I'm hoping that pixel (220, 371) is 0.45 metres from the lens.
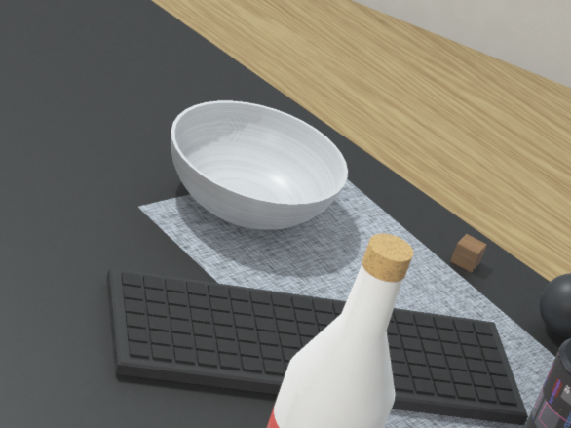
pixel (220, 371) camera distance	1.53 metres
